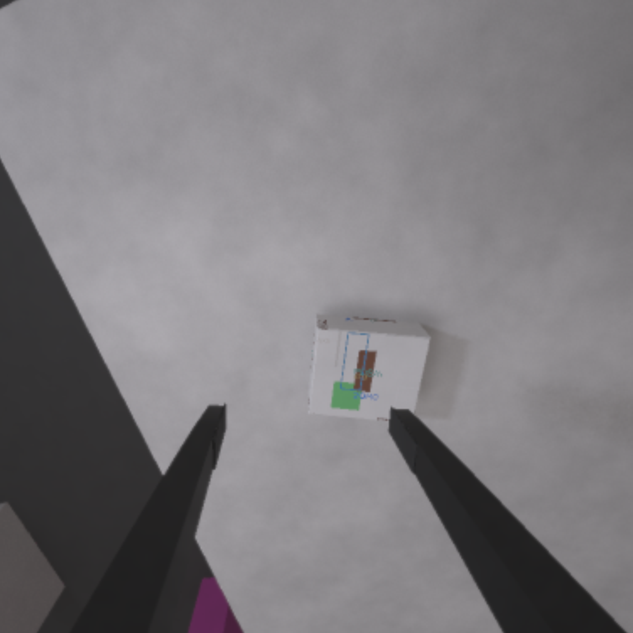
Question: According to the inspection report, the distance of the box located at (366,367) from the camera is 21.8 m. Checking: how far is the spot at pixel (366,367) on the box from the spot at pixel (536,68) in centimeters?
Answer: Approx. 17.4 cm.

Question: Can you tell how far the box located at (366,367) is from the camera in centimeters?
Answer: 21.8 m can't be right. It looks like about 21.8 cm.

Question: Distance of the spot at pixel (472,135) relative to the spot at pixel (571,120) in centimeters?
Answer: Approx. 4.8 cm.

